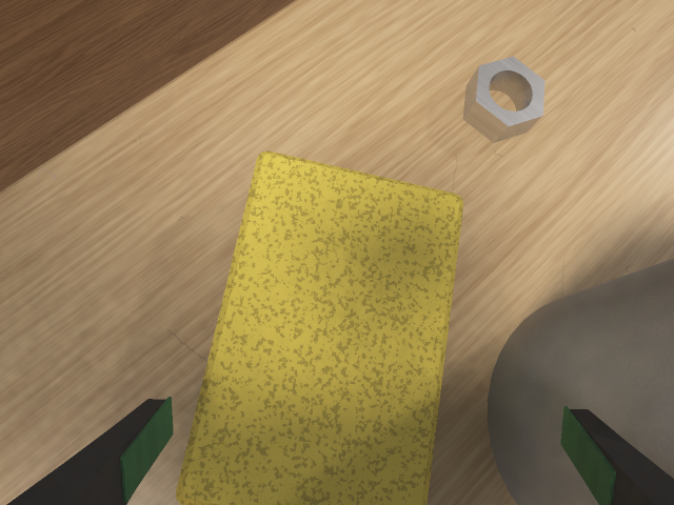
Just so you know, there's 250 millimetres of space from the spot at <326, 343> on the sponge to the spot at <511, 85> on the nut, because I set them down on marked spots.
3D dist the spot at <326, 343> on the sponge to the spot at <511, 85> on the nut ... 250 millimetres.
